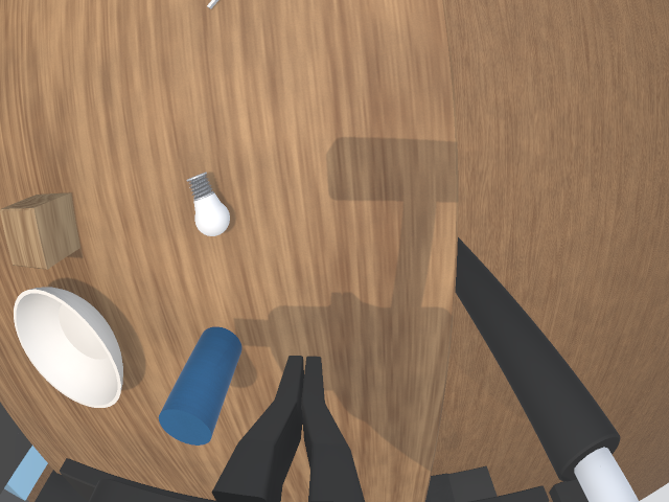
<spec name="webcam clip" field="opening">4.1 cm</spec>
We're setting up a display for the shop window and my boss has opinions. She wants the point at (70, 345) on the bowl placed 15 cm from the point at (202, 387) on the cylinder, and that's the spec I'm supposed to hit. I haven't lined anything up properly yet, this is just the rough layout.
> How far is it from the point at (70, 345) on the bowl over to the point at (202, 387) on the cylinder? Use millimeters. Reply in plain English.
A string stretched from the point at (70, 345) on the bowl to the point at (202, 387) on the cylinder would measure 162mm.
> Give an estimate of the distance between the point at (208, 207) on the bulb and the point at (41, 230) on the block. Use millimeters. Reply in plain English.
The 3D distance between the point at (208, 207) on the bulb and the point at (41, 230) on the block comes to 111mm.
